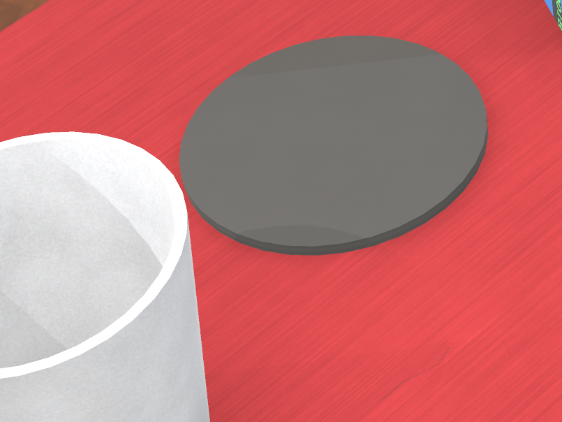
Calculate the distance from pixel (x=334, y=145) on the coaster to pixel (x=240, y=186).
0.033m
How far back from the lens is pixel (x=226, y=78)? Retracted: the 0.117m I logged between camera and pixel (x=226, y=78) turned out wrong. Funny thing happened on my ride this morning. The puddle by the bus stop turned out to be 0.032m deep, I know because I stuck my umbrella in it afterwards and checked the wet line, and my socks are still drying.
0.581m
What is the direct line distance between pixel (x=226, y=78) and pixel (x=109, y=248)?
0.141m
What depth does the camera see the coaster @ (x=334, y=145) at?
0.54m
